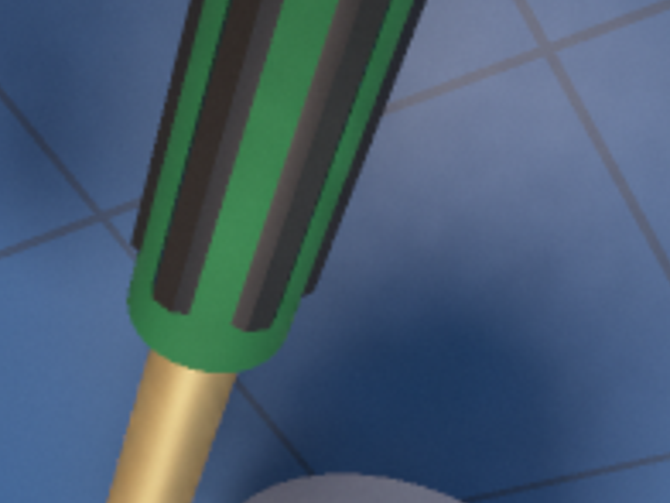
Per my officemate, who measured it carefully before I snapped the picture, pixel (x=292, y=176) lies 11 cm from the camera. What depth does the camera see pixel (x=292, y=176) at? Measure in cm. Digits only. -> 11
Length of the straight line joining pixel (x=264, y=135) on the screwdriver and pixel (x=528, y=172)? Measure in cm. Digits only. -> 3
